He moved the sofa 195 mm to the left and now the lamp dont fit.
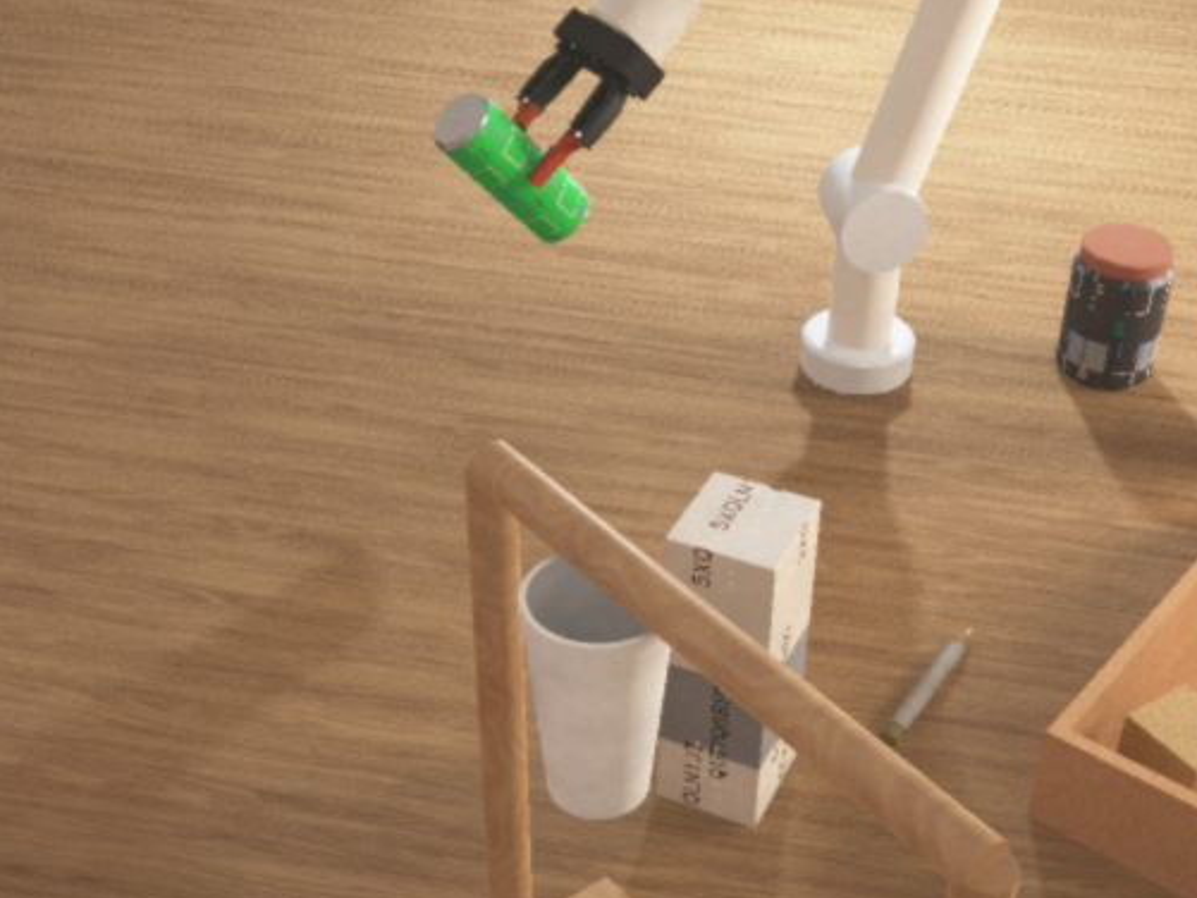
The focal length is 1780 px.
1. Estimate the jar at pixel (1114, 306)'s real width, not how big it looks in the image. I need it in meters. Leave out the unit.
0.081
